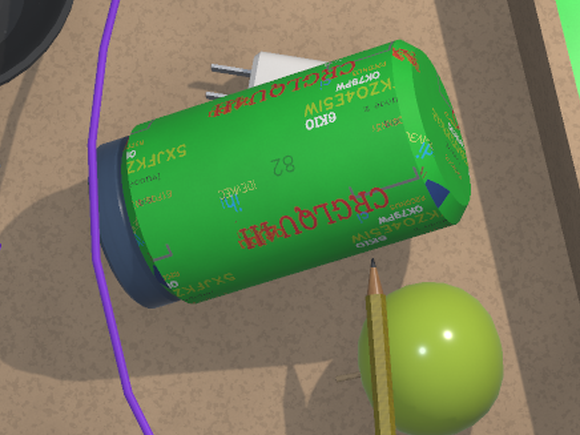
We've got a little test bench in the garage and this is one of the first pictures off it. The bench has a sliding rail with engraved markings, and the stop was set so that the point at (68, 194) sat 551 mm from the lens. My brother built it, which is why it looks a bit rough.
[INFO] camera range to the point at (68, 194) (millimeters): 551
